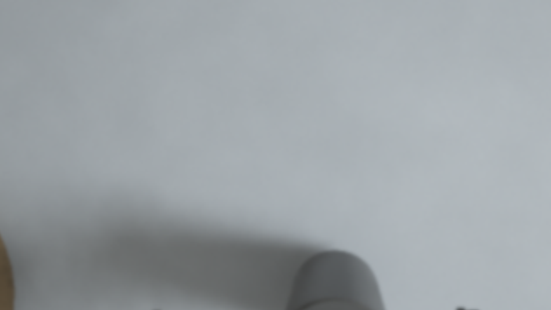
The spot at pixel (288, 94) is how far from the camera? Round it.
7 inches
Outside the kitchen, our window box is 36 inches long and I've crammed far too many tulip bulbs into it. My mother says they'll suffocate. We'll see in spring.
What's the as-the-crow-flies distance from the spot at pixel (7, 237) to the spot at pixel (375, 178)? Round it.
5 inches
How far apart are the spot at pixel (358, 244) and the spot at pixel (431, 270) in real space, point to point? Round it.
1 inch
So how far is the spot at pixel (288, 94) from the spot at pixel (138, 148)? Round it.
2 inches
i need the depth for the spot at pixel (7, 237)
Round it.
8 inches
